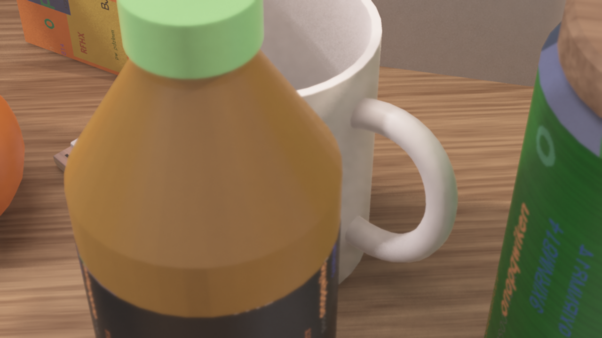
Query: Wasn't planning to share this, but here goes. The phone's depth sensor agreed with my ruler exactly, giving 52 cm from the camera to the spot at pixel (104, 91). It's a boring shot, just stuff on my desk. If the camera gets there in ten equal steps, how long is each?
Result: That comes to 5.2 cm.
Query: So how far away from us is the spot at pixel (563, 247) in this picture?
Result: 30.5 cm from the camera.
